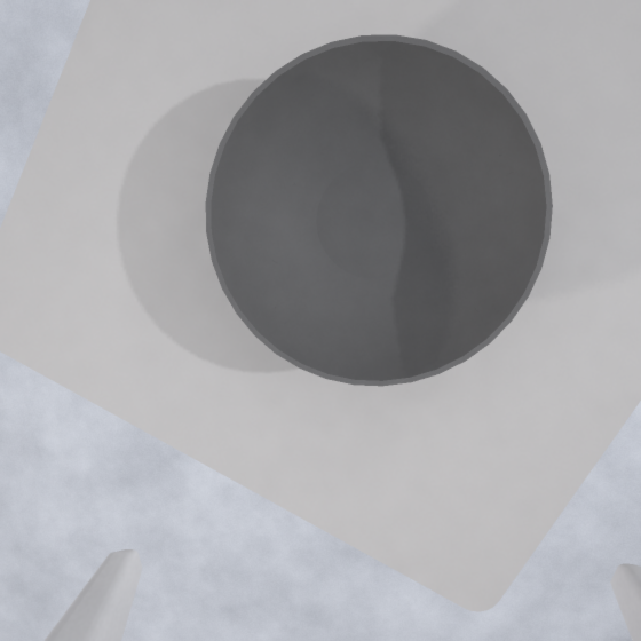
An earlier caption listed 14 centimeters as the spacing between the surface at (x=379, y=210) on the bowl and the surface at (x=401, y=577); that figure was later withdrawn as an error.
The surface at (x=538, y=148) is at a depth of 27 centimeters.
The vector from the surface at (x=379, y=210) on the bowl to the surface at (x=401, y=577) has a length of 26 centimeters.
